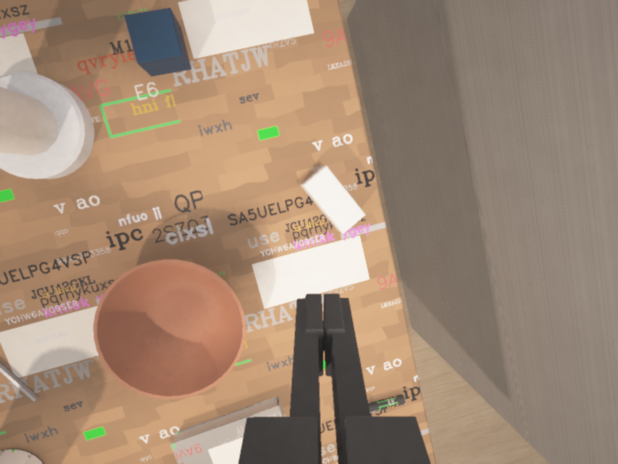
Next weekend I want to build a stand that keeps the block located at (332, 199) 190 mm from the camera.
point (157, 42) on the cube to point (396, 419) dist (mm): 319
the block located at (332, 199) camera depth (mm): 328
